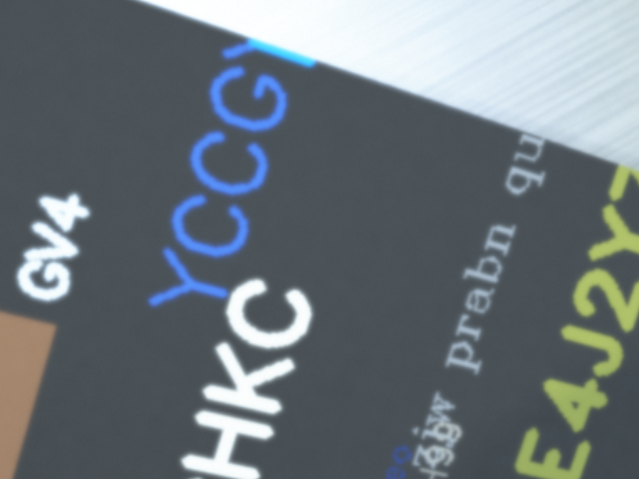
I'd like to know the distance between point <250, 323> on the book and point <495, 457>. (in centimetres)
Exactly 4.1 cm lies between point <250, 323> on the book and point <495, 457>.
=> 4.1 cm
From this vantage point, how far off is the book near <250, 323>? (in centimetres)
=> about 12.6 cm
